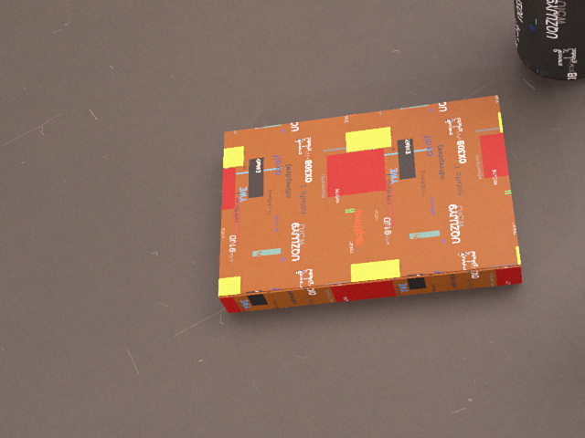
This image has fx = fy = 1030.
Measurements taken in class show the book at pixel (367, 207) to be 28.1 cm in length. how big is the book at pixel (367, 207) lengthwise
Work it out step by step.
True size ≈ 28.1 cm (your figure)
There's nothing to calculate: the length is 28.1 cm.
